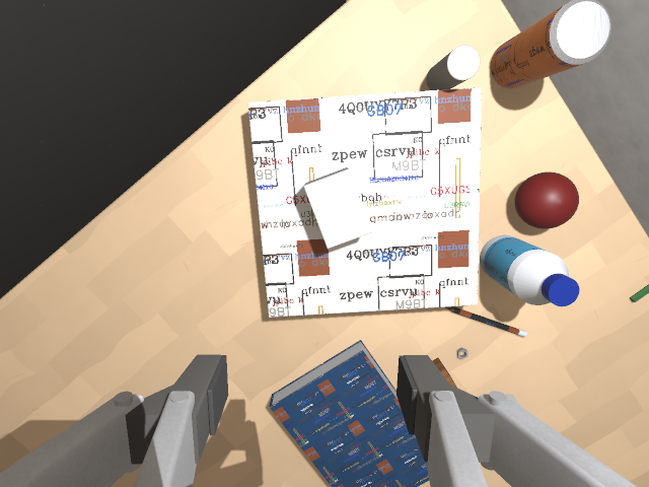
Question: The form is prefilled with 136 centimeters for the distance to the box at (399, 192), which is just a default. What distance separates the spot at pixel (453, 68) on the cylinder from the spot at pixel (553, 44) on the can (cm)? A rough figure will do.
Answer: 9 centimeters

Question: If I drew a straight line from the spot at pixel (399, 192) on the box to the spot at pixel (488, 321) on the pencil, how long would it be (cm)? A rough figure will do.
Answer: 22 centimeters

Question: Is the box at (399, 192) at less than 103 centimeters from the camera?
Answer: yes

